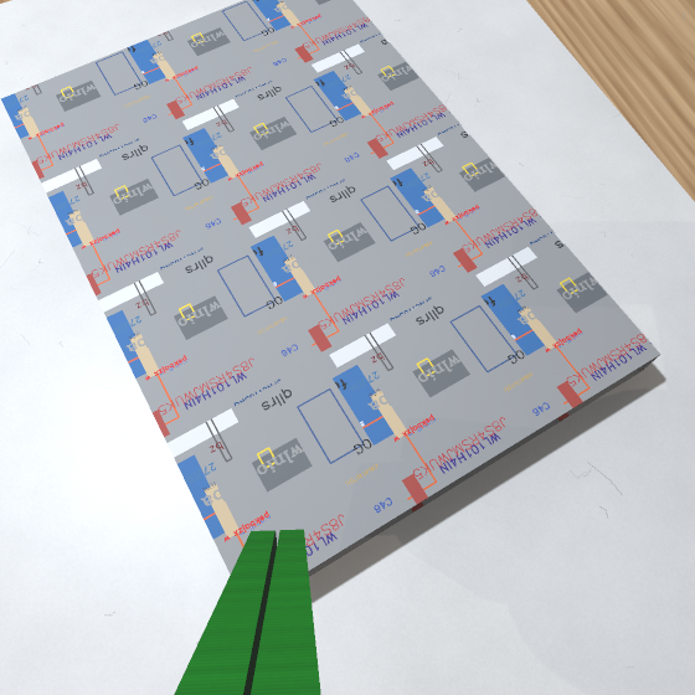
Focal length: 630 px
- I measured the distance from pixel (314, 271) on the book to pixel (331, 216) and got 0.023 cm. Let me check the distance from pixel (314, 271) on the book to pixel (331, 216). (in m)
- Roughly 0.023 m. The 0.023 cm figure must have the wrong number or unit.
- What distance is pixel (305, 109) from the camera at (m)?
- 0.242 m.
